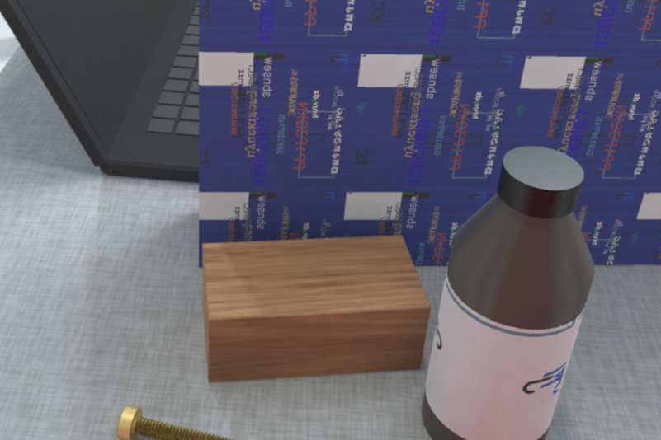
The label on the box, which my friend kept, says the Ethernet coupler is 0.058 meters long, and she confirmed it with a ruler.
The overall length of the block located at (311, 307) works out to 0.104 meters.
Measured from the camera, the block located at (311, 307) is 0.408 meters away.
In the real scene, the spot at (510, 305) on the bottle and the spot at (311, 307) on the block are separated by 0.102 meters, point to point.
